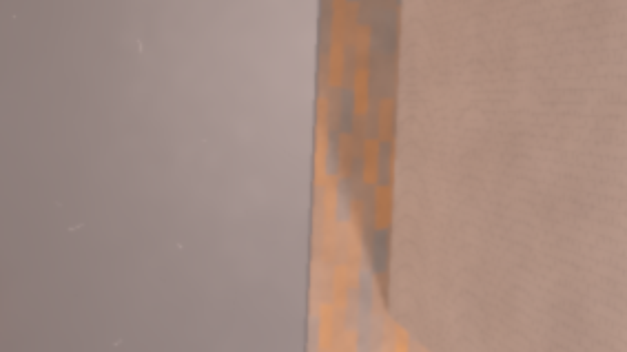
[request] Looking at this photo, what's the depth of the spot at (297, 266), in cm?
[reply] 46.8 cm
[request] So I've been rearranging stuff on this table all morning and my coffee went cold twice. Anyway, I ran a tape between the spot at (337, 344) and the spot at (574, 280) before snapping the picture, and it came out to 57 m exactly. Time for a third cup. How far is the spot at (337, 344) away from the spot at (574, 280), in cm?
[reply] 57 m can't be right. It looks like about 56.7 cm.
